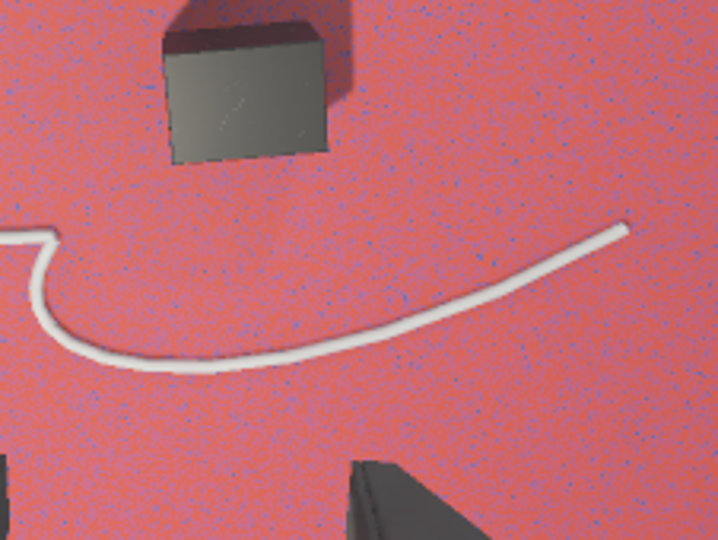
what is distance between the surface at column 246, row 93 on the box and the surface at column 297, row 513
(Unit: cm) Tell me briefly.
roughly 25 cm
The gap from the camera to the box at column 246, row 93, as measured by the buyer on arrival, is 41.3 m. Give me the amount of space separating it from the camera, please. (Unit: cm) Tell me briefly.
That 41.3 m doesn't fit this picture. I'd estimate 41.3 cm.
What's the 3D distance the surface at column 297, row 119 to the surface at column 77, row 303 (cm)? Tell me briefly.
About 15.7 cm.
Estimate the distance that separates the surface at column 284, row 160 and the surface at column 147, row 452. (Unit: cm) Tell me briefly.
~17.3 cm
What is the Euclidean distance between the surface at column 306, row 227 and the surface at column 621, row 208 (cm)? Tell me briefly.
About 15.3 cm.
